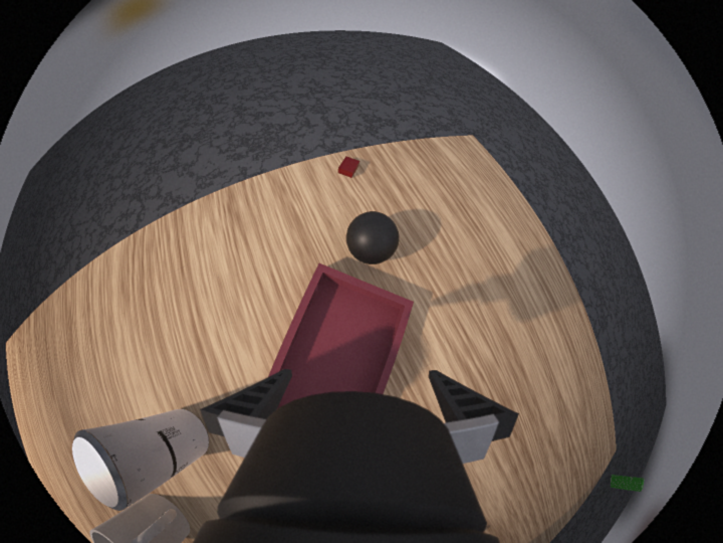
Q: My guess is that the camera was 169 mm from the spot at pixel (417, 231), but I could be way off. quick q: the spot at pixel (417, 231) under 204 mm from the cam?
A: No
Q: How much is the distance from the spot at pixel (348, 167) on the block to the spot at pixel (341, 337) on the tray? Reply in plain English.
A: ~204 mm
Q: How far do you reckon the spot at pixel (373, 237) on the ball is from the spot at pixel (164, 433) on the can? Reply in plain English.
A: About 239 mm, straight-line.
